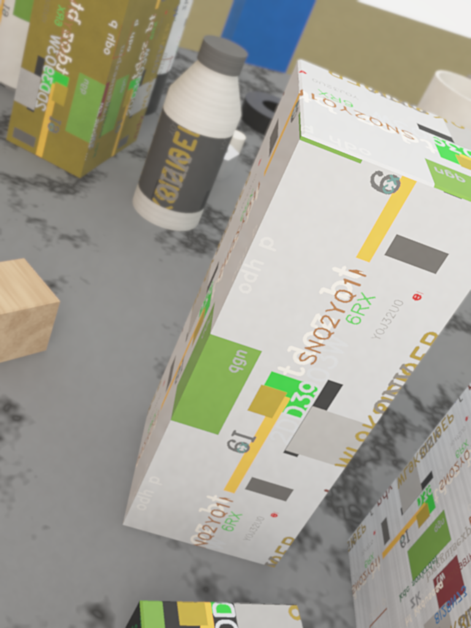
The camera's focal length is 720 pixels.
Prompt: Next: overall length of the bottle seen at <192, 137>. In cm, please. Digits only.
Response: 13.1

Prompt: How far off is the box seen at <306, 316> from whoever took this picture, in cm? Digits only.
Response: 23.8

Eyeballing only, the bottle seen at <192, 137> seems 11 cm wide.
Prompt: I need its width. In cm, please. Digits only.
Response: 5

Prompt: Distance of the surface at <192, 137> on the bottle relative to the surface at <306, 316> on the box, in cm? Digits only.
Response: 26.2

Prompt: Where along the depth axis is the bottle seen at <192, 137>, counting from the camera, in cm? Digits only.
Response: 46.7

